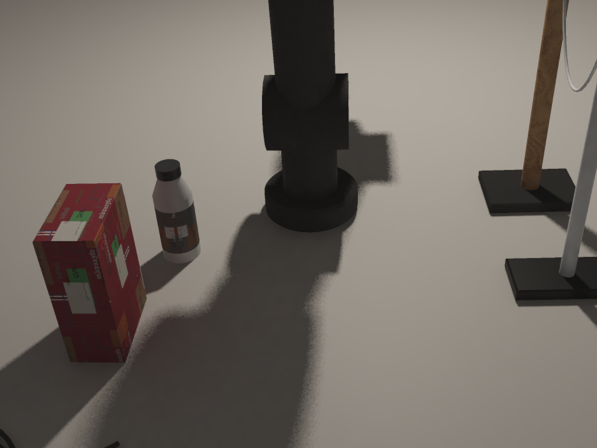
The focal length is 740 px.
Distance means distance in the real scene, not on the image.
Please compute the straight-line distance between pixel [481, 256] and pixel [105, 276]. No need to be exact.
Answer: They're about 45cm apart.
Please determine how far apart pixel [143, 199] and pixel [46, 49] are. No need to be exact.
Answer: 67cm
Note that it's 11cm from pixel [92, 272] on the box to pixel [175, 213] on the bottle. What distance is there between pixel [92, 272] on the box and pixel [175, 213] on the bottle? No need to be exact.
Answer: Using the given value, 11cm.
